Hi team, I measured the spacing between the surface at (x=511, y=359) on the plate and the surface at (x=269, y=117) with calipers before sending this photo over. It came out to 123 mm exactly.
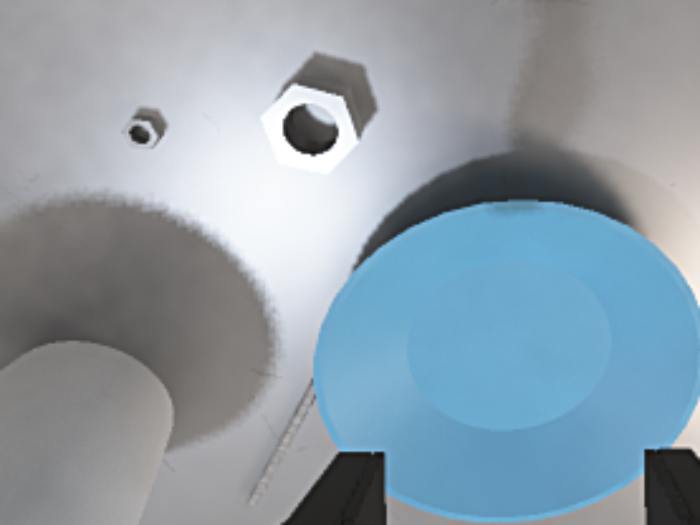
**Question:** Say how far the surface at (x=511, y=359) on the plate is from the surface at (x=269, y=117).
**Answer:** Straight line: 123 mm.

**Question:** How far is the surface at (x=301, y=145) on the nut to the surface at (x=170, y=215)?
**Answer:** It comes to 54 mm.

